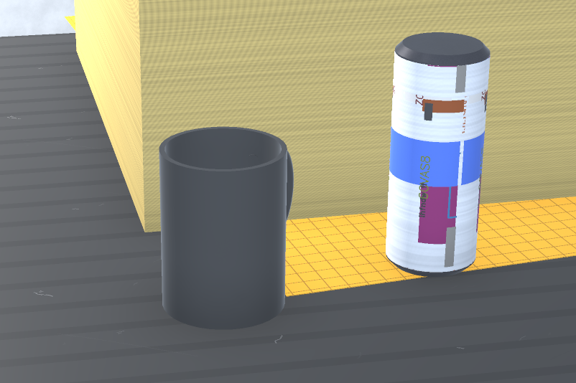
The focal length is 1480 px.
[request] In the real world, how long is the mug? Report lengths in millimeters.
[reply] close to 114mm
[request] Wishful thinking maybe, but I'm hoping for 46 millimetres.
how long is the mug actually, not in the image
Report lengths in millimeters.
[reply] That's around 114mm.
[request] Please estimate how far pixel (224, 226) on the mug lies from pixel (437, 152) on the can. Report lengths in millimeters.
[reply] Somewhere around 135mm.
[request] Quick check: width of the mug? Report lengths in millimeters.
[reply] Around 67mm across.
